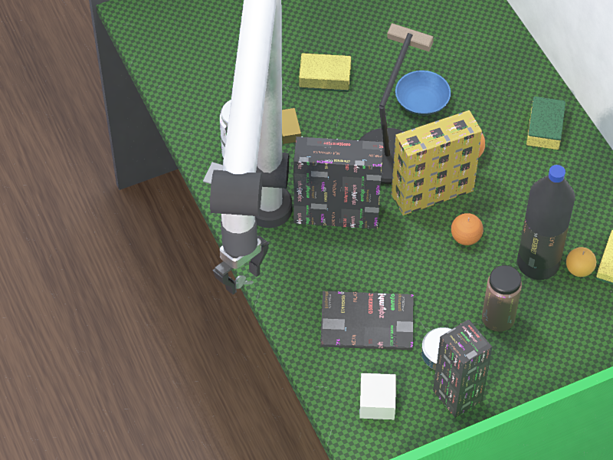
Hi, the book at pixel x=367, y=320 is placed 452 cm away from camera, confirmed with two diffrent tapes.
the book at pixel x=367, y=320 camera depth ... 452 cm
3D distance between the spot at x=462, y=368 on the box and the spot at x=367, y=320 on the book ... 43 cm
